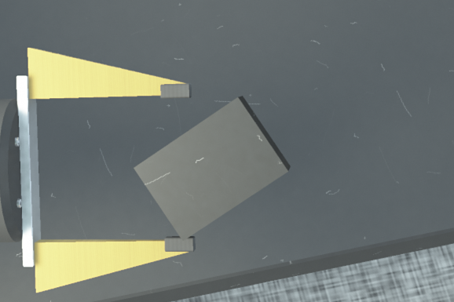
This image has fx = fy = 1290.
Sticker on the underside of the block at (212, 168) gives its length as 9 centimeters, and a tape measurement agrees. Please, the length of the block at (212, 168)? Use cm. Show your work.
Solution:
True span ≈ 9.0 cm (your figure)
So the length is 9.0 cm.
